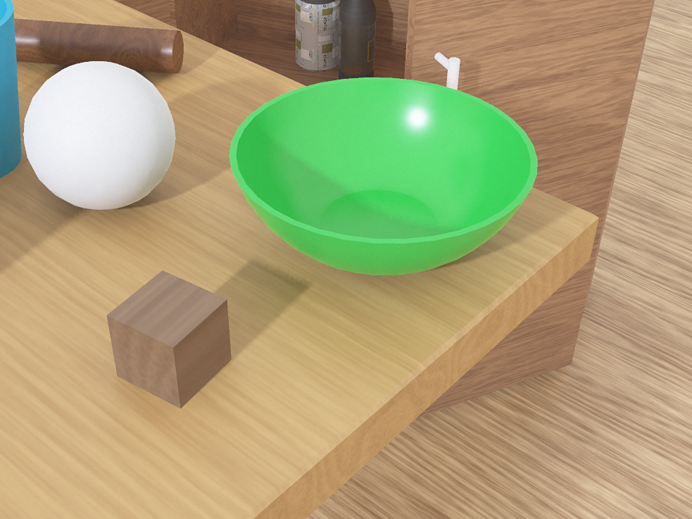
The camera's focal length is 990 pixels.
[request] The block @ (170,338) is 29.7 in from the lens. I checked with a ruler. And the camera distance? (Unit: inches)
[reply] 29.7 in from the camera.
